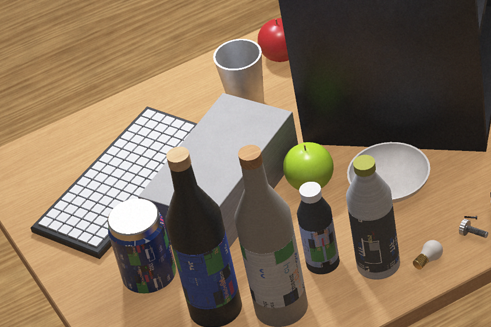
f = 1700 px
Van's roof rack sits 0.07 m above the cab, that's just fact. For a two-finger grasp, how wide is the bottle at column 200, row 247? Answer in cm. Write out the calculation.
Distance from the camera ≈ 229.8 cm
Edge pixels: (171, 243), (224, 230)
Apparent size = √((224 − 171)² + (243 − 230)²) = 55 px
True size = distance from the camera × apparent size ÷ focal length = 229.8 × 55 ÷ 1700 = 7.4 cm
